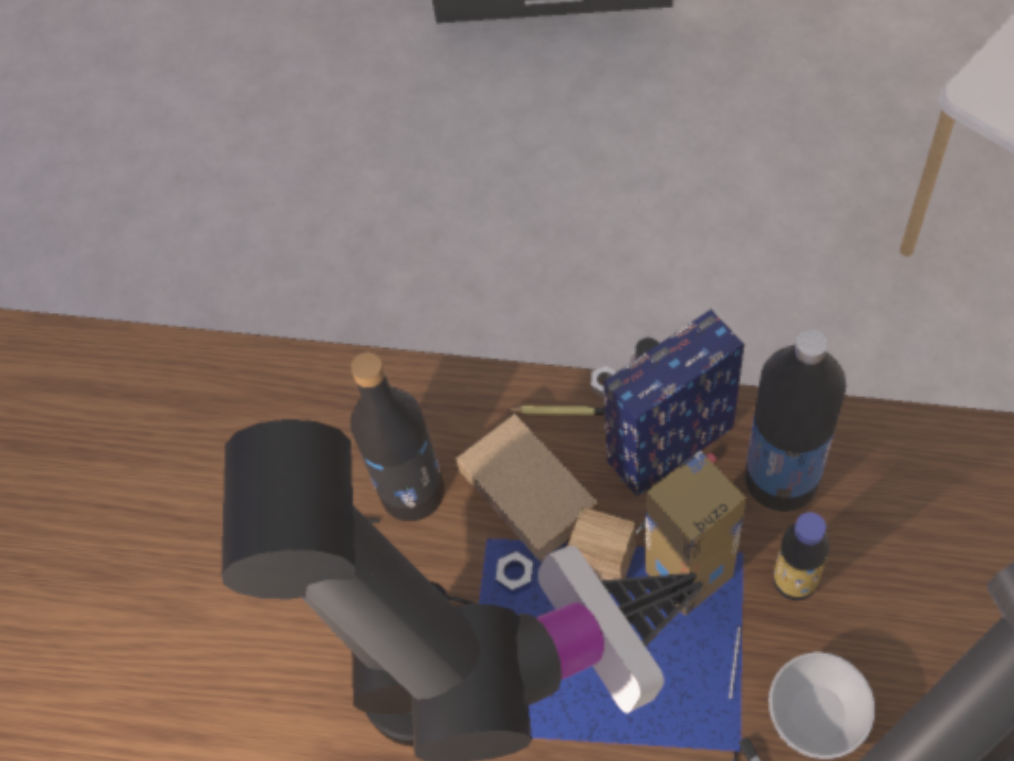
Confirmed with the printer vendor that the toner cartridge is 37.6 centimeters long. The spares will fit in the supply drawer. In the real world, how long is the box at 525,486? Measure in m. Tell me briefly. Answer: I'd say 0.16 meters.
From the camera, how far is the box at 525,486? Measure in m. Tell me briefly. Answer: I'd say 1.48 meters.
